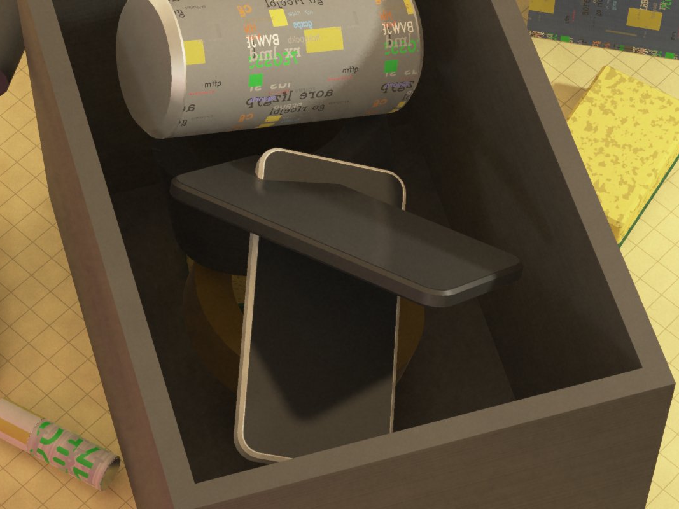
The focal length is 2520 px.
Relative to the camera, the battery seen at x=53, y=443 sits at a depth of 46.7 in.
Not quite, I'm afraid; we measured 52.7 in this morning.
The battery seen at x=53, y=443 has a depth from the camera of 52.7 in.
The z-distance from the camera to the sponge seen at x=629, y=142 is 56.5 in.
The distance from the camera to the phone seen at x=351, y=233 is 46 in.
